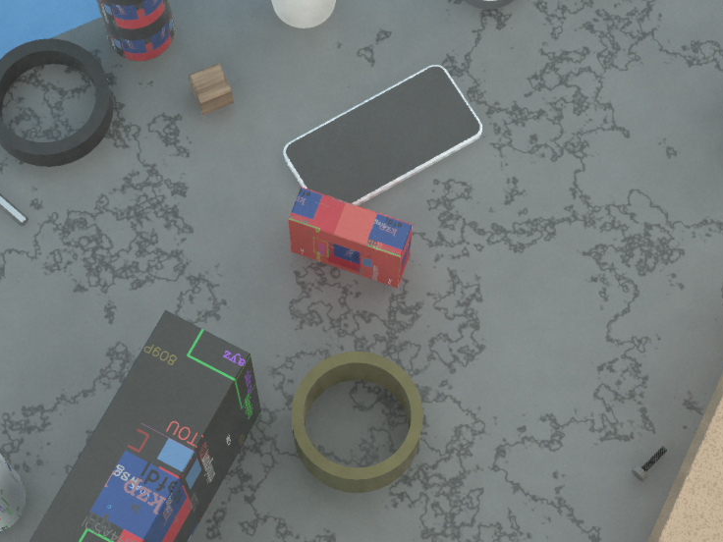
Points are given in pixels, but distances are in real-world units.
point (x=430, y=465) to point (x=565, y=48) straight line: 14 inches
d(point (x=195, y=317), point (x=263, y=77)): 8 inches
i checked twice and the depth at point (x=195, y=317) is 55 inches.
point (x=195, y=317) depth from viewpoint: 55 inches
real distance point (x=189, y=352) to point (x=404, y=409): 9 inches
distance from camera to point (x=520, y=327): 55 inches
